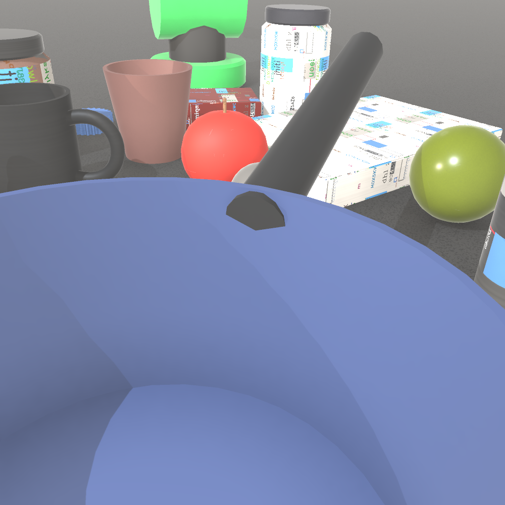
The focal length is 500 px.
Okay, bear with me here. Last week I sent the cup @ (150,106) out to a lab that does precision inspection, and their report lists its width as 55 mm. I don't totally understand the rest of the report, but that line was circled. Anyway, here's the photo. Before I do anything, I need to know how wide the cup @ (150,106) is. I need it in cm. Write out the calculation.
True size ≈ 5.5 cm (from the question)
There's nothing to calculate: the width is 5.5 cm.
